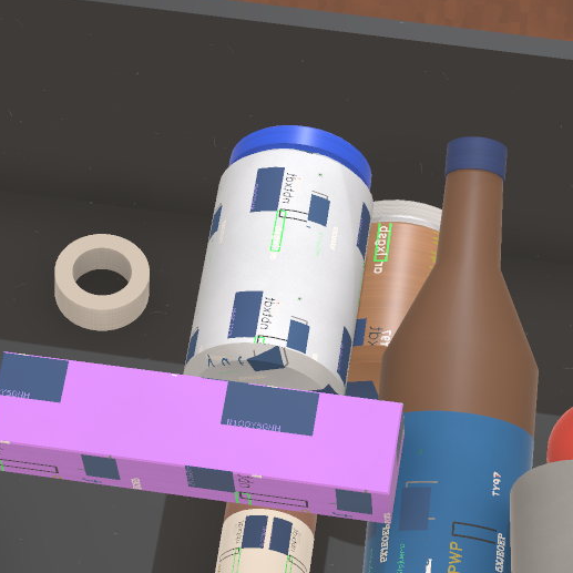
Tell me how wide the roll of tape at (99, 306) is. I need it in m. It's about 0.05m across.
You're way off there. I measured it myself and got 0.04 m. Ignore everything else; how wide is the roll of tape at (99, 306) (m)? It's 0.04m.
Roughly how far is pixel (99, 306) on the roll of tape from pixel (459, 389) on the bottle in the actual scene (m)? It comes to 0.2m.
